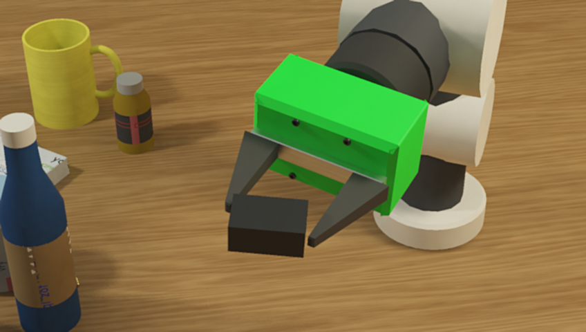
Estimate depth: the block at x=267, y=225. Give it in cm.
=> 62 centimeters from the camera.
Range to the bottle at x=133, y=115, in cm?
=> Maybe 129.5 centimeters.
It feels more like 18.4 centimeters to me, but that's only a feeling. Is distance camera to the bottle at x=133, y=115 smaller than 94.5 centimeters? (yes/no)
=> no
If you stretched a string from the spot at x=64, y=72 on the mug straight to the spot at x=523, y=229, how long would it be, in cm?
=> Roughly 56.4 centimeters.
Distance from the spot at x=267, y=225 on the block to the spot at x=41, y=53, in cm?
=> 76.4 centimeters
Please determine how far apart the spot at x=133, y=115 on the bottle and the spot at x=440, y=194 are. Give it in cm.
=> It comes to 37.4 centimeters.
